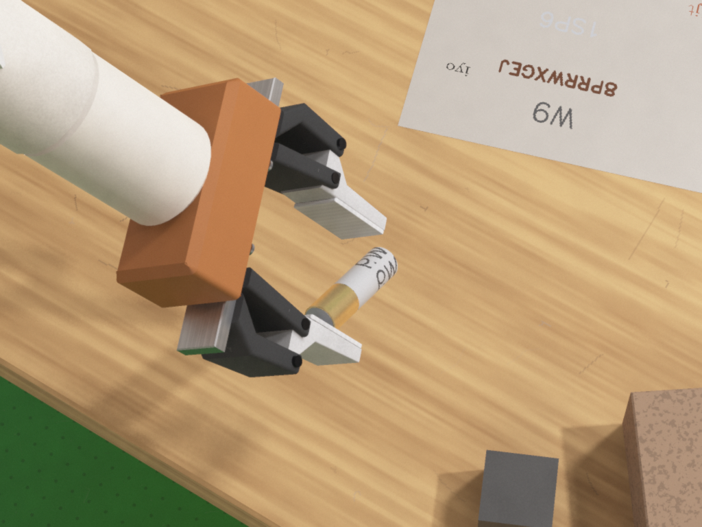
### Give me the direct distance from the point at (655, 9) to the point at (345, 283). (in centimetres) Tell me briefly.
Roughly 26 cm.

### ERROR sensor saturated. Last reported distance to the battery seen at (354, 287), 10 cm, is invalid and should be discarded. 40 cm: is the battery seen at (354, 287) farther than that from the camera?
Yes.

